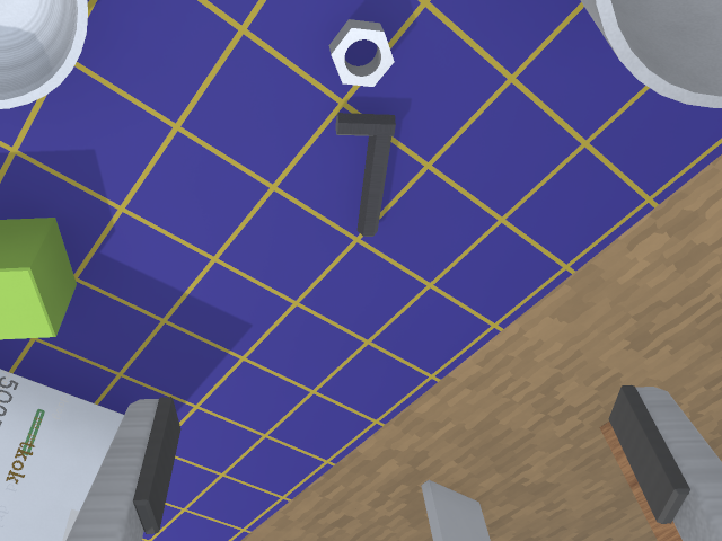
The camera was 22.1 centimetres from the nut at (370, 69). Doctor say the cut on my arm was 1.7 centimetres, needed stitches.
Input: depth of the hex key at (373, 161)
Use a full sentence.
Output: The range from the camera to the hex key at (373, 161) is 24.2 centimetres.
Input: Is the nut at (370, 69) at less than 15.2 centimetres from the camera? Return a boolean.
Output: False
